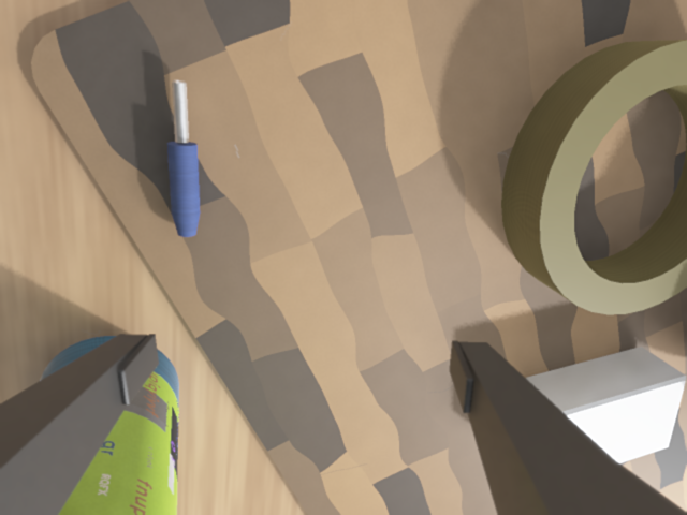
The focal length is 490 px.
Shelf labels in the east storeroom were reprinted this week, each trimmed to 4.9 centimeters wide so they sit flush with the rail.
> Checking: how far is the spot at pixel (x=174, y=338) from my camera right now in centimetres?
~17.8 centimeters
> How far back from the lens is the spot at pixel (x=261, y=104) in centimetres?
~15.4 centimeters
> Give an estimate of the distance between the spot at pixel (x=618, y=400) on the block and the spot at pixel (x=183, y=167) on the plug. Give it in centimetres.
~20.5 centimeters
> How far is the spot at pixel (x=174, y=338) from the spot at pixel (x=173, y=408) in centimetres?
~2.7 centimeters
